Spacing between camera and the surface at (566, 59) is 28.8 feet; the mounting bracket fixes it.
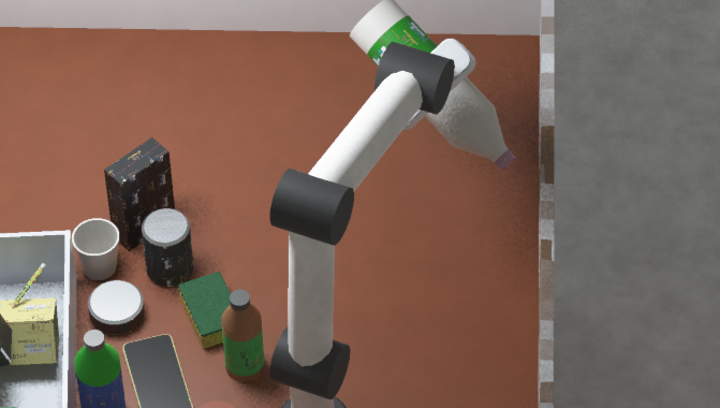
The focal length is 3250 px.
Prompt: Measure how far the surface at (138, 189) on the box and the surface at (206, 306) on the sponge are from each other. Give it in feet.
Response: 0.9 feet

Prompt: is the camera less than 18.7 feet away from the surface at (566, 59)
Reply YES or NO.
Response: NO

